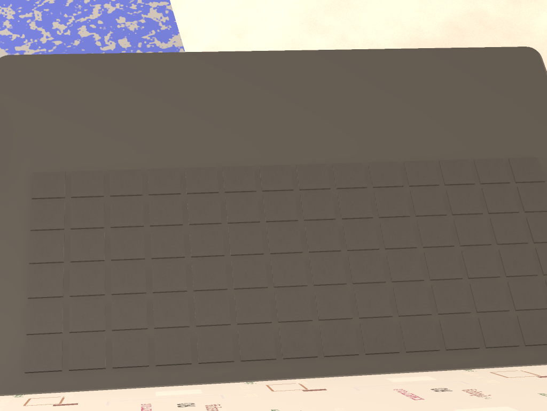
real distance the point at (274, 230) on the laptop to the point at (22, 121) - 145mm.
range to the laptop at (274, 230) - 512mm.
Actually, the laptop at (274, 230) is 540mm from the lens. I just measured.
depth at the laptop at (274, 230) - 540mm.
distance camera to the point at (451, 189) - 566mm.
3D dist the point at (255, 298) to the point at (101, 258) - 80mm.
